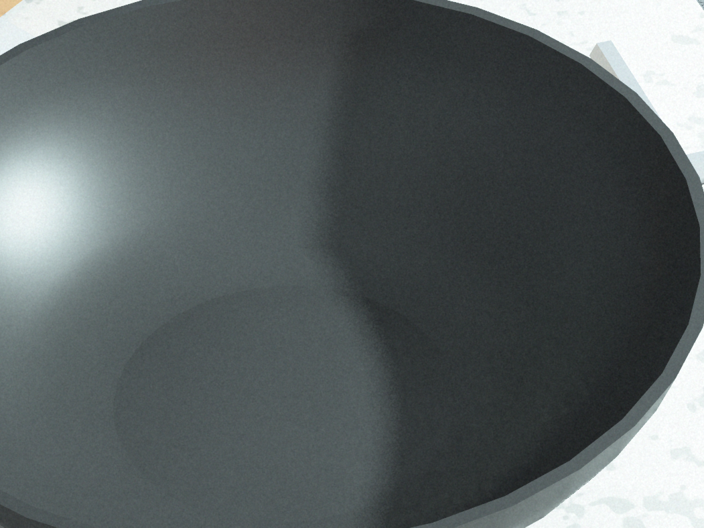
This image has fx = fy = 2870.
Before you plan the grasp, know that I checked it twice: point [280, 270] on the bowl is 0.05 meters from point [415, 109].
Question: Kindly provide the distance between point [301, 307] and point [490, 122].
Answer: about 0.062 meters

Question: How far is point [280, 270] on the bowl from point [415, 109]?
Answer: 0.05 meters

